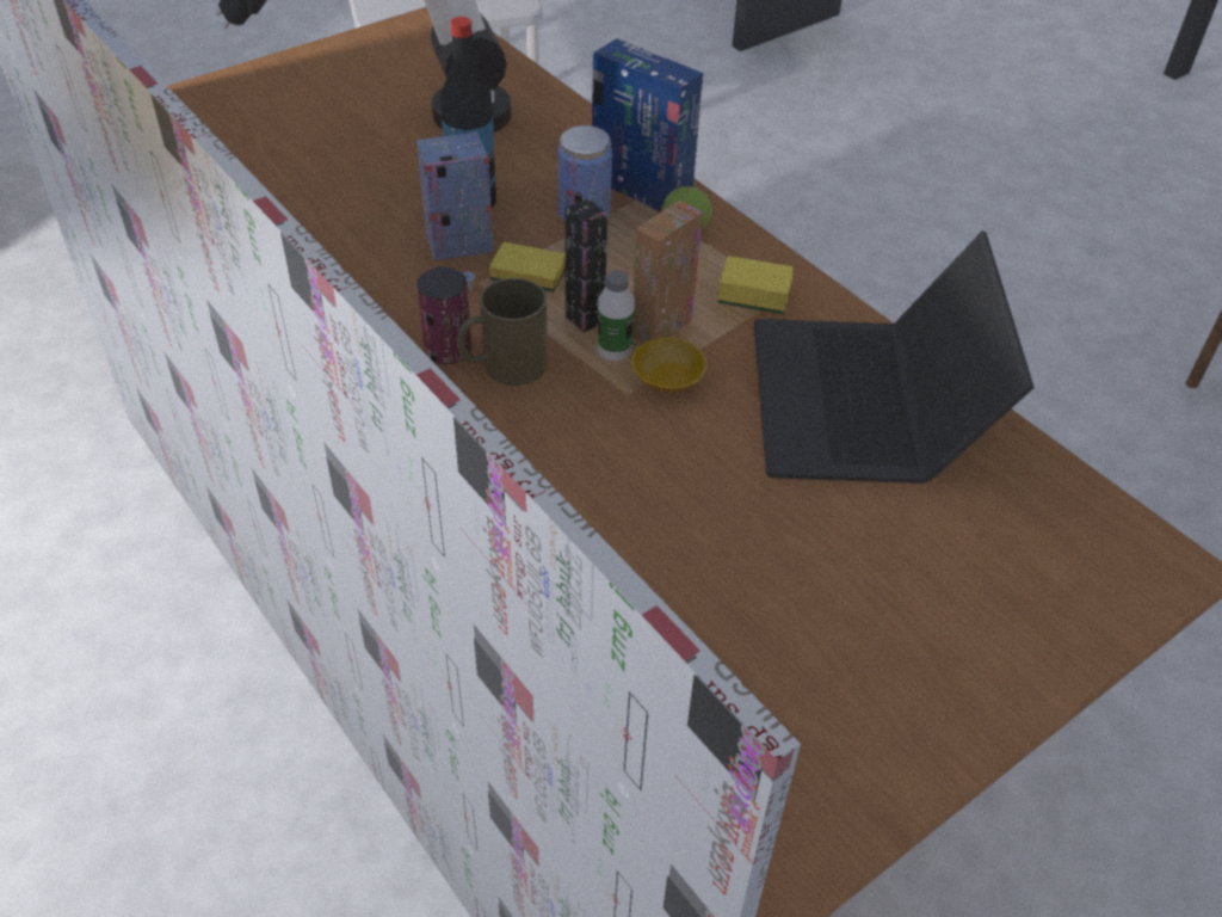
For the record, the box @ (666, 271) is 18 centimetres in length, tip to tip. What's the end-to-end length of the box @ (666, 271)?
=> 18 centimetres
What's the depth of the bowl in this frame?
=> roughly 166 centimetres
